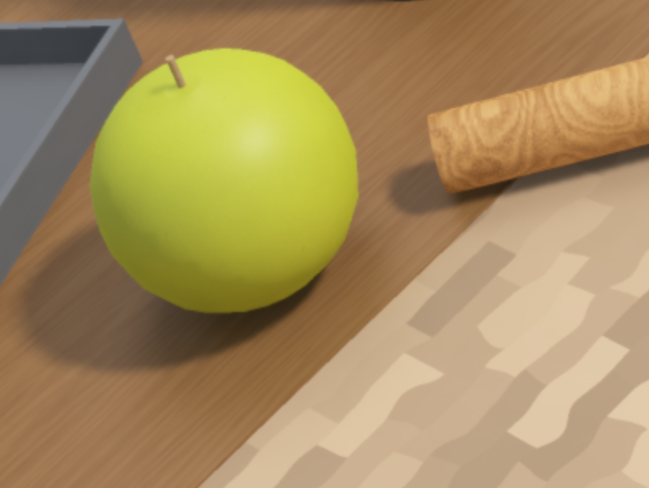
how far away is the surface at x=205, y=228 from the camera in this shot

approx. 57.6 cm

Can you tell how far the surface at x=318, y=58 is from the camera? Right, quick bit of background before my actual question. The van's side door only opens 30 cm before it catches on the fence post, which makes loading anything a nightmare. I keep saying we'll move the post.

approx. 71.1 cm

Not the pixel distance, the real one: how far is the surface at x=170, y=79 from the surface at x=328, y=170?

approx. 5.3 cm

